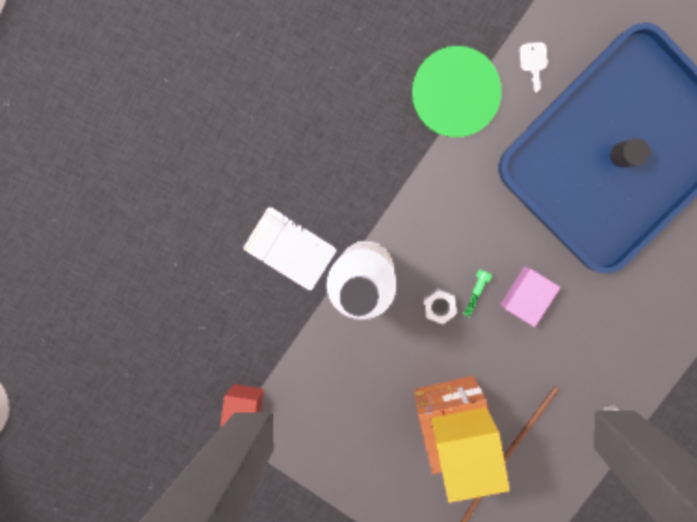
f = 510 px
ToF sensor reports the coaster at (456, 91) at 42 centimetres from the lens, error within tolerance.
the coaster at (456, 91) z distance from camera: 42 centimetres
